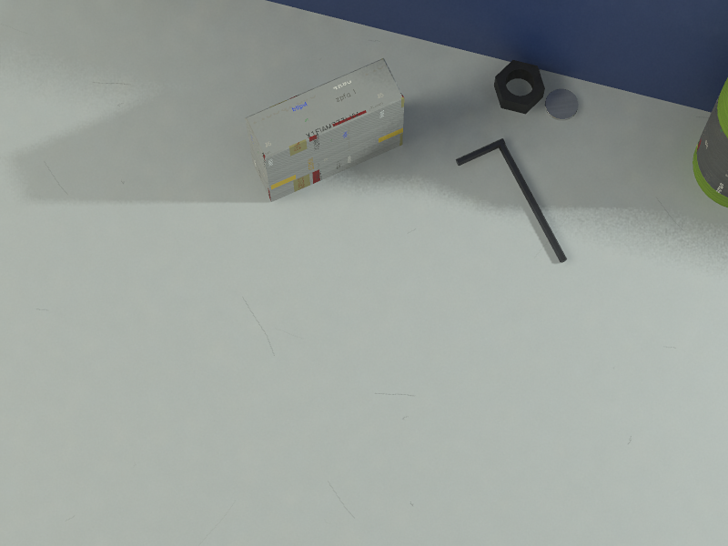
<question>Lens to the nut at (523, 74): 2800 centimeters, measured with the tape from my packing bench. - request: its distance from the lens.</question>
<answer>It looks closer to 109.8 centimeters, so I'd double-check that 2800 centimeters.</answer>
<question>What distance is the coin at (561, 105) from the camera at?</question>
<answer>109.8 centimeters</answer>
